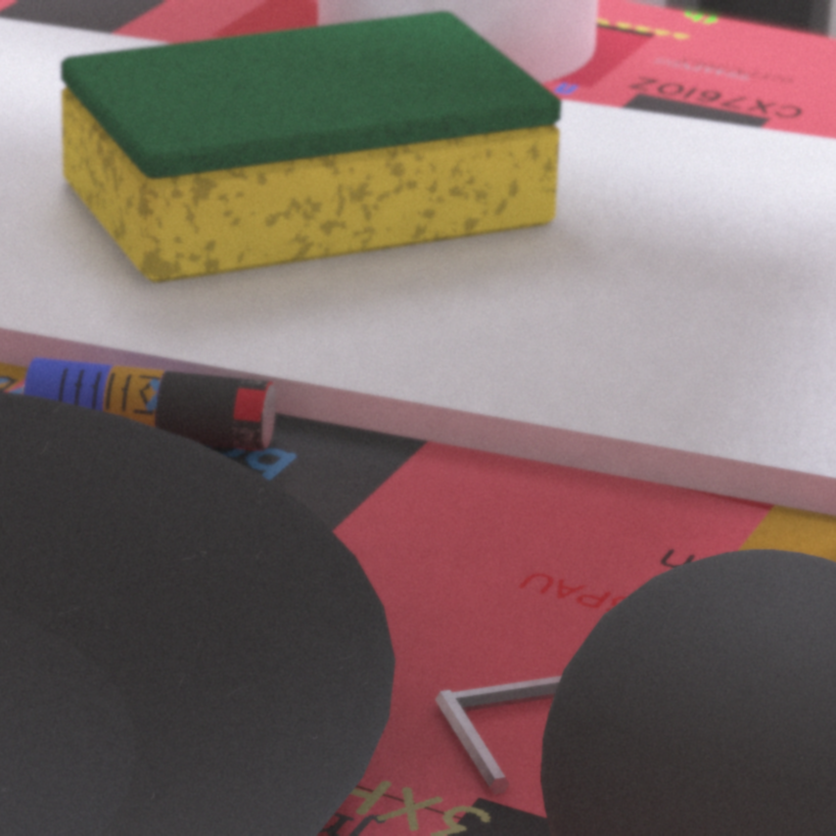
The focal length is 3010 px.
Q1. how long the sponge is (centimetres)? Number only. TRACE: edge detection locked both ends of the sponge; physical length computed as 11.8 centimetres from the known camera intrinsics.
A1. 11.8

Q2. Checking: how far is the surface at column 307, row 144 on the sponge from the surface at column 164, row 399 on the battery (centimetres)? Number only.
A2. 8.3

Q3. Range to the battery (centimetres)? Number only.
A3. 60.8

